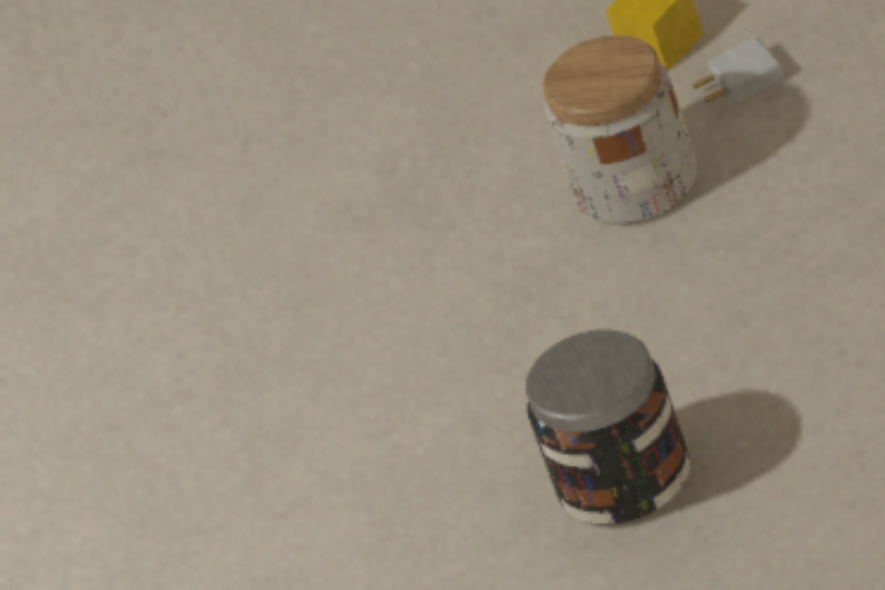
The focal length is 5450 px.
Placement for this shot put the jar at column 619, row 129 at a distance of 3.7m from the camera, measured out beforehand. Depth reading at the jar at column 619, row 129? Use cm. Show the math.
Depth ~ 370.0 cm (from the question)
Answer: 370.0 cm
